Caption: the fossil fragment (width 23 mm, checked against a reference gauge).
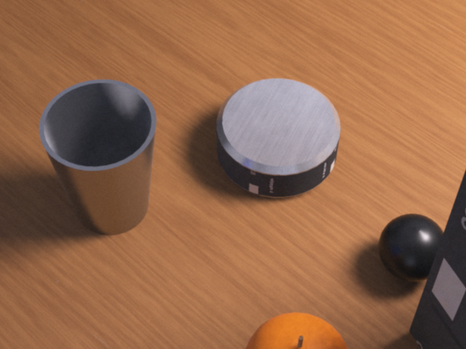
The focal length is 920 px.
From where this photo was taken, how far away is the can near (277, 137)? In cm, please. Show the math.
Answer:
Real size ~ 8.3 cm
Edges: (216, 137), (339, 137)
Size in pixels = 339 - 216 = 123 px
Distance from the camera = focal length * real size / size in pixels = 920 * 8.3 / 123 = 62.1 cm
